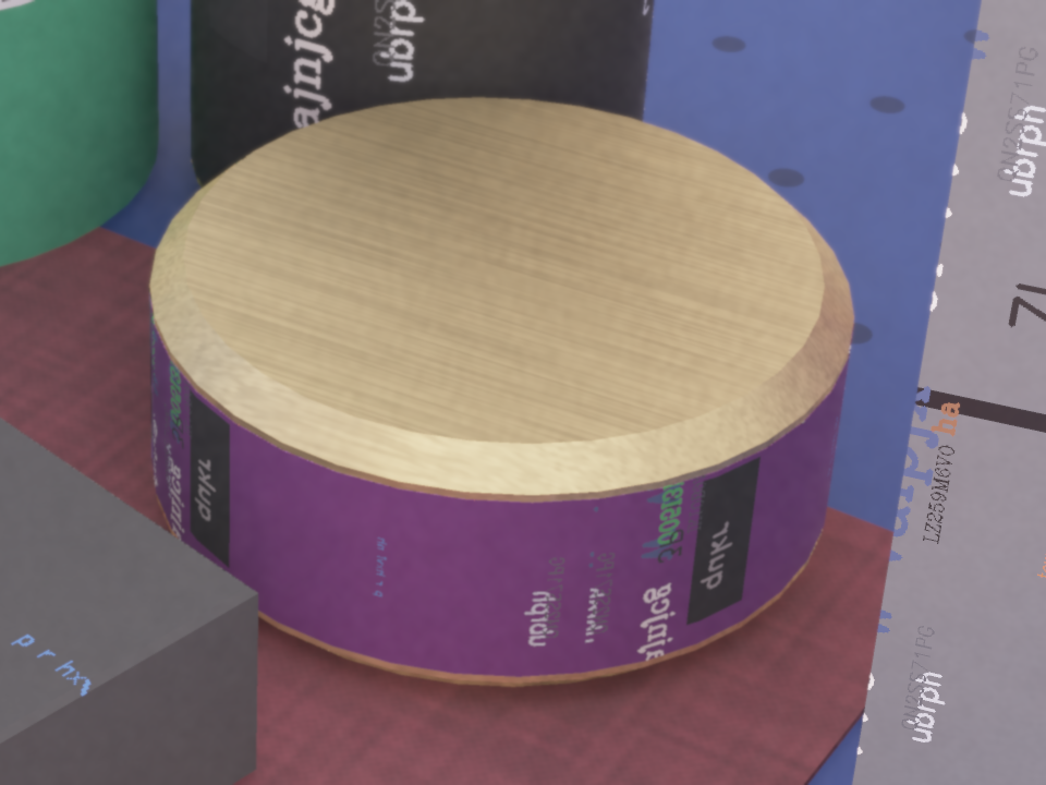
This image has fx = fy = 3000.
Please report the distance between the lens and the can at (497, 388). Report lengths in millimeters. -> 339 mm
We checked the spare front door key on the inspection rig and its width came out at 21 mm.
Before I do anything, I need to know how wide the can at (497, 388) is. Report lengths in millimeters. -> 82 mm
